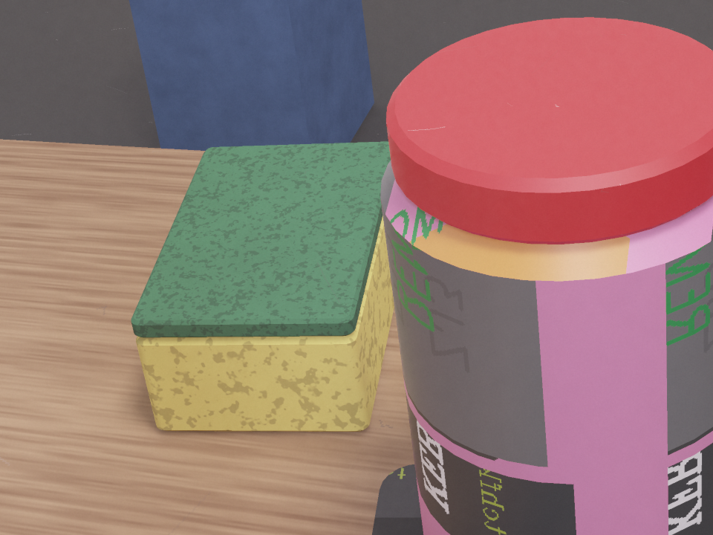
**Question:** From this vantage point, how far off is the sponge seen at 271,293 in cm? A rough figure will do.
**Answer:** 44

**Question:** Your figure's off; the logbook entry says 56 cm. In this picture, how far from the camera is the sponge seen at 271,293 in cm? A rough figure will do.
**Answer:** 56

